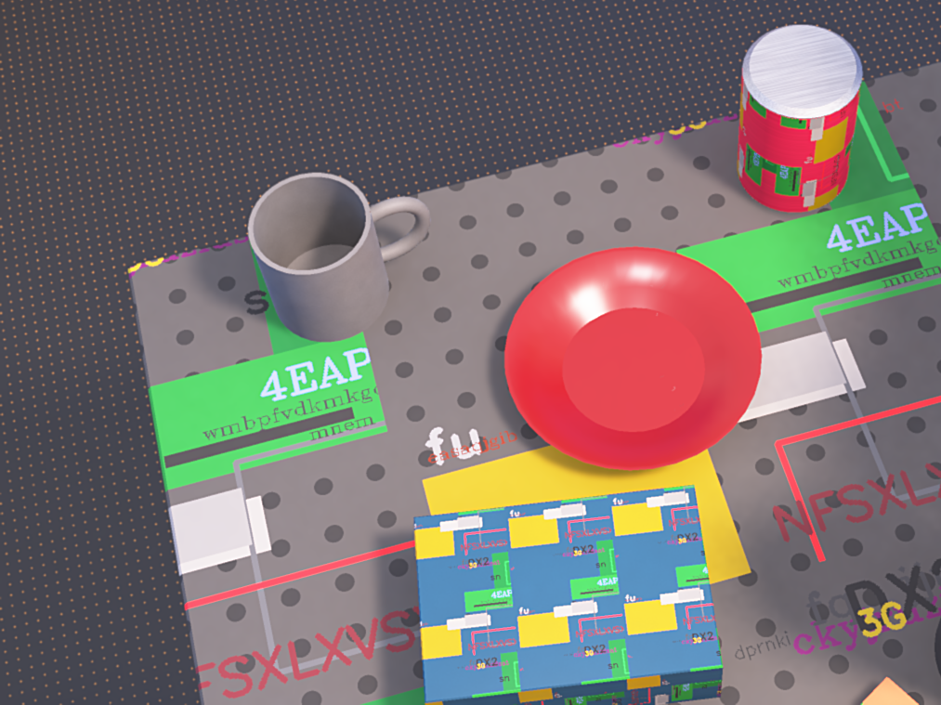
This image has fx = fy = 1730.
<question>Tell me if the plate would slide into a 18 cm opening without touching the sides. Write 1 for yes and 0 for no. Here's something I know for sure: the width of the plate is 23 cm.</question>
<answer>0</answer>
